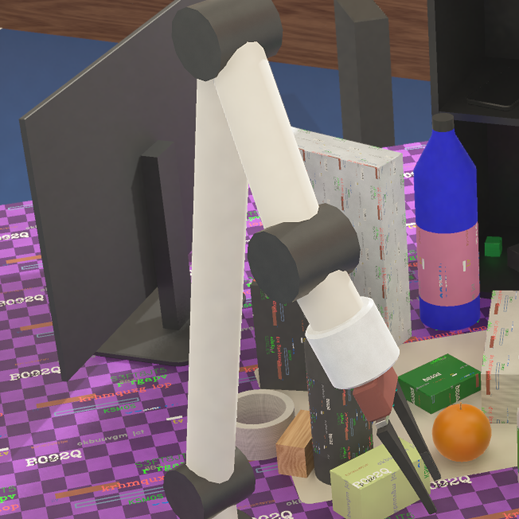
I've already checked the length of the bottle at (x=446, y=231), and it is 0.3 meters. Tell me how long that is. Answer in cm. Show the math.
True size = 30.0 cm (as stated)
There's nothing to calculate: the length is 30.0 cm.
